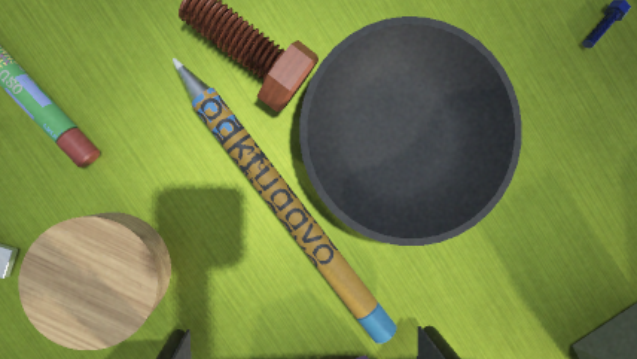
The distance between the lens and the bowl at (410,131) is 189 millimeters.
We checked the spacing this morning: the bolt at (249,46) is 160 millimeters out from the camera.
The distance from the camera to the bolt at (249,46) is 160 millimeters.
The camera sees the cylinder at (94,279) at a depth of 142 millimeters.
